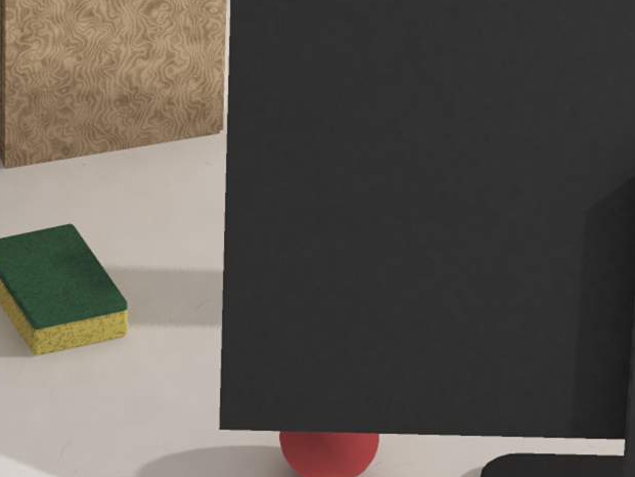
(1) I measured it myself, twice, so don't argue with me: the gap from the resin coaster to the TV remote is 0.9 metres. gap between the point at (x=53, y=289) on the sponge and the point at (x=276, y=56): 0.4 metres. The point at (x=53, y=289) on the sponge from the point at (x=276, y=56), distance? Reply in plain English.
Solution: Straight line: 0.4 metres.
